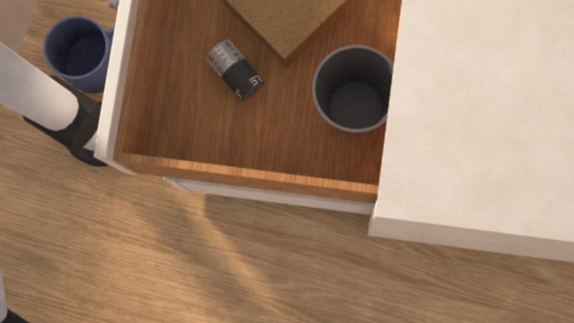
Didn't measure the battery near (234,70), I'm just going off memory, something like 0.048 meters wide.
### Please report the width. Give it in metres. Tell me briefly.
Somewhere near 0.032 meters.

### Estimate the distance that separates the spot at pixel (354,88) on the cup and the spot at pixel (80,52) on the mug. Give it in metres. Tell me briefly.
Roughly 0.401 meters.

